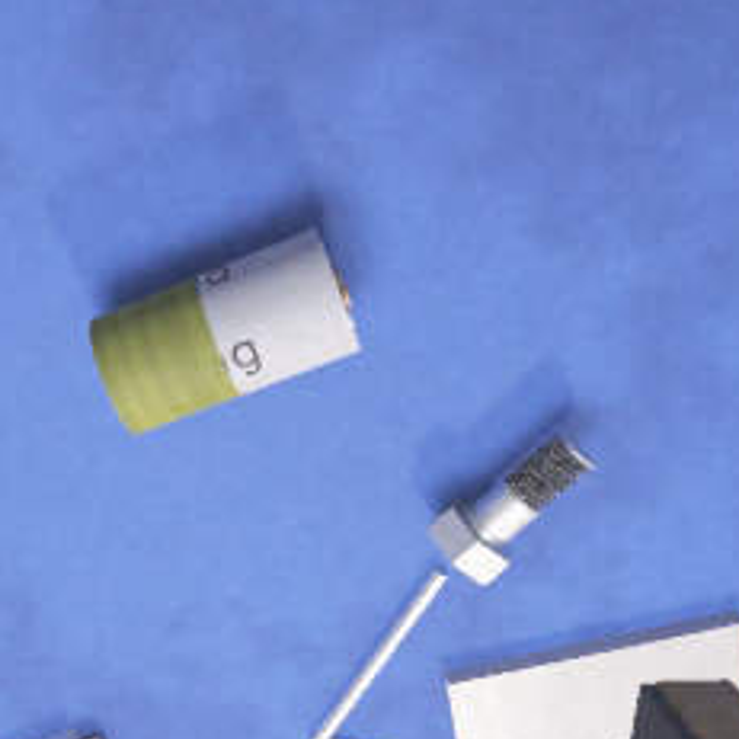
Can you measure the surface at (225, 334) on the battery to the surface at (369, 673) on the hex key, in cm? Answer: approx. 12.5 centimeters
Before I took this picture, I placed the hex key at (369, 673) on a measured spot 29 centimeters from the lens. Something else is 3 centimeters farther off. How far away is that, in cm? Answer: 32 centimeters
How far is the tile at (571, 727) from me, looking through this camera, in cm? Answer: approx. 31.2 centimeters
